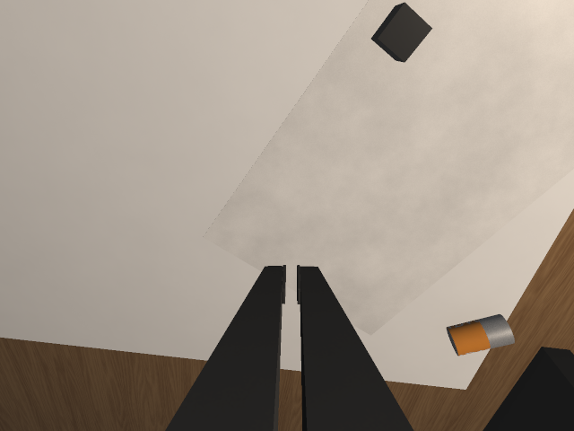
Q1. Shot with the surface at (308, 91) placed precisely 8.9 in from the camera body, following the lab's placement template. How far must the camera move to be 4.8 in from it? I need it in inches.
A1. 4.1

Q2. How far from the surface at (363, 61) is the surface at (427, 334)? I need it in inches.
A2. 10.4

